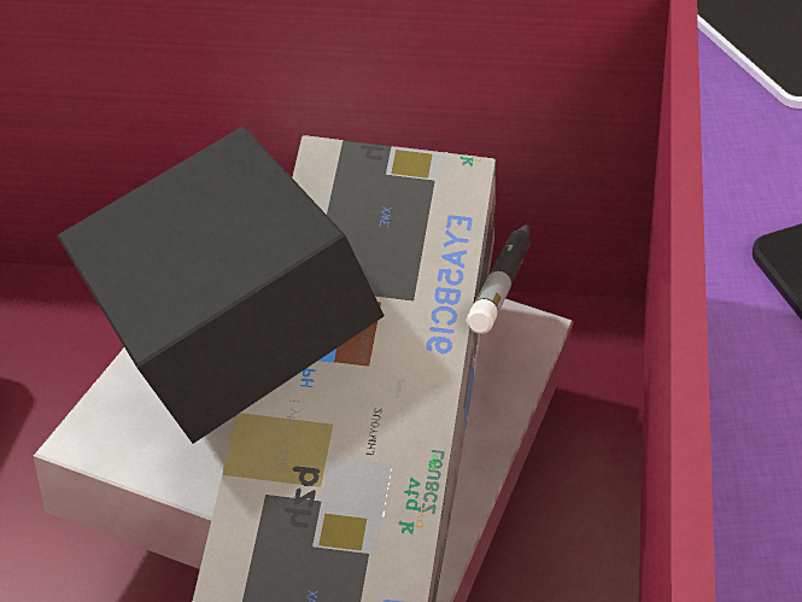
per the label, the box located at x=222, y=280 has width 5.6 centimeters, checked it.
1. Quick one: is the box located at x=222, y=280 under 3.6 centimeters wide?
No.
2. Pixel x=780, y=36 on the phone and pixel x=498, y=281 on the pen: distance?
29.9 centimeters.
